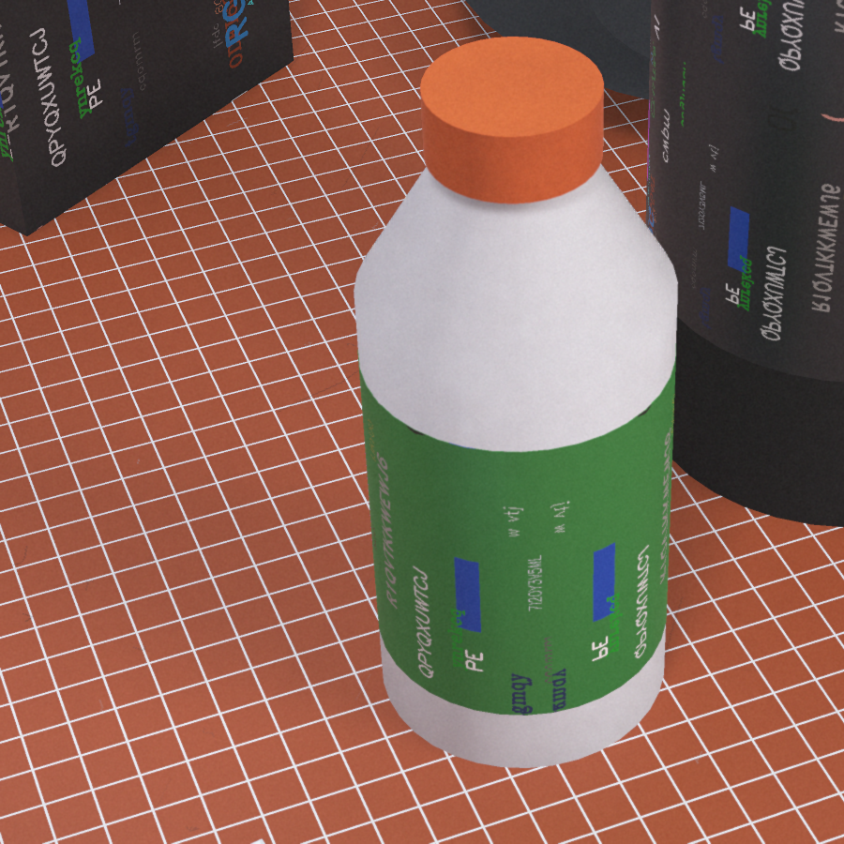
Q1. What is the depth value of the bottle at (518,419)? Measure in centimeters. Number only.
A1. 40

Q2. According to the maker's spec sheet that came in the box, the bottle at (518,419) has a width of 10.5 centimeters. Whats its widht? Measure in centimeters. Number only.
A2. 10.5

